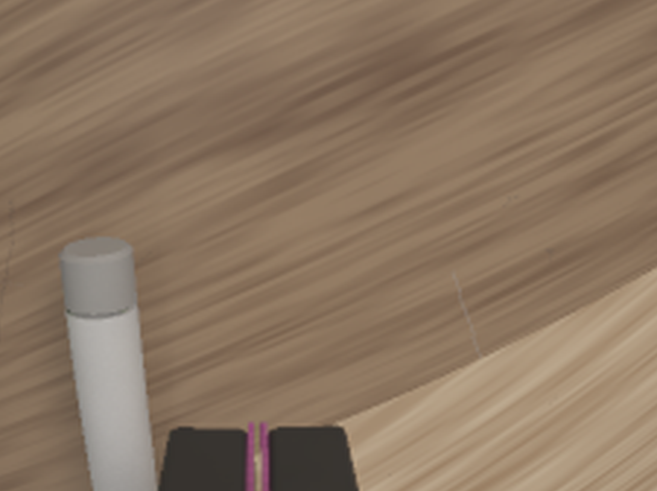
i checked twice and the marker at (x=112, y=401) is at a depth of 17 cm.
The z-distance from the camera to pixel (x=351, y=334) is 19.1 cm.
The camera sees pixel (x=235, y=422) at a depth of 19.6 cm.
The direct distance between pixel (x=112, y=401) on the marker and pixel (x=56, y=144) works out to 6.7 cm.
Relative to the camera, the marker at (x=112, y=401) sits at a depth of 17 cm.
